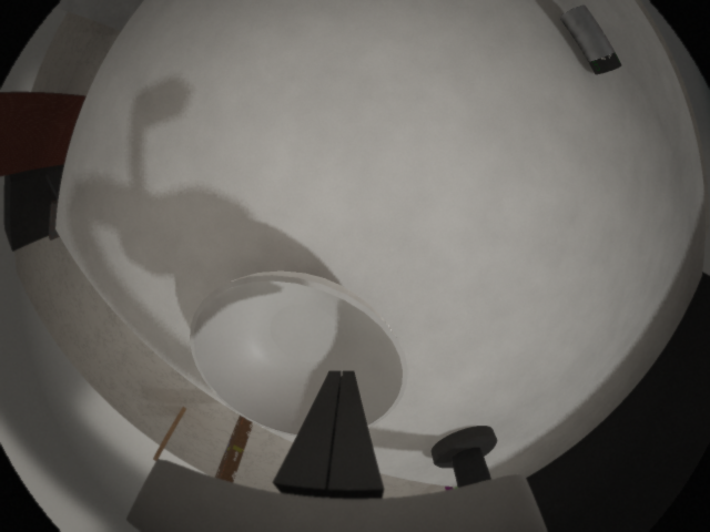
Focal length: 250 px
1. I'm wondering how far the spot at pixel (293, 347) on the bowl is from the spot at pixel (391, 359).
~80 mm
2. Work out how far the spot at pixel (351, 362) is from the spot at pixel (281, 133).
~170 mm
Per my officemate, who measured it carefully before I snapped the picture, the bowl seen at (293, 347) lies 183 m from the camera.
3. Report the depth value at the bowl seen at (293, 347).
About 183 mm, going by the photo. Is 183 m a typo?
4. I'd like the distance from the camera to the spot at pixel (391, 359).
~147 mm
